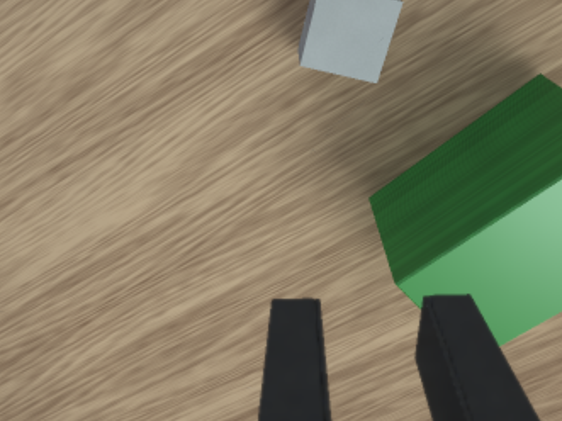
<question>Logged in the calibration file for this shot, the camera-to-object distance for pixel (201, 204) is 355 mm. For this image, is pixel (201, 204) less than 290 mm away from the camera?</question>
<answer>No.</answer>
